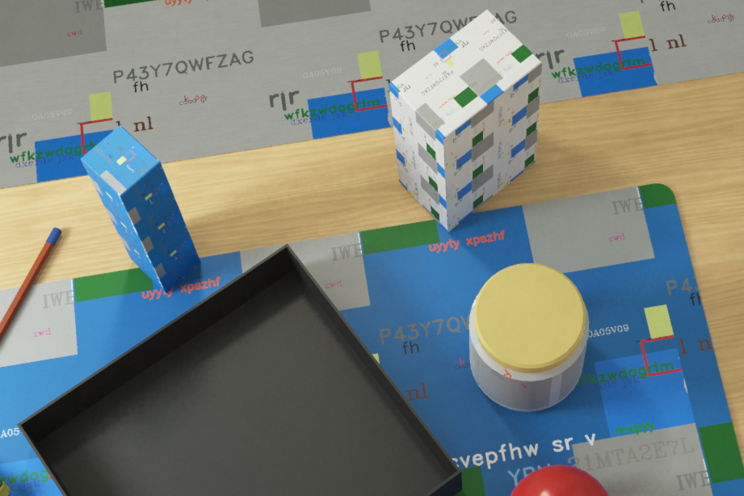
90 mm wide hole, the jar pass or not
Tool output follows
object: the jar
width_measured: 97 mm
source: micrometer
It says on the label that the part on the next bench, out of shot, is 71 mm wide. no
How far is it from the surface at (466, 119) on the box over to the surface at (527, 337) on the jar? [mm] I get 183 mm.
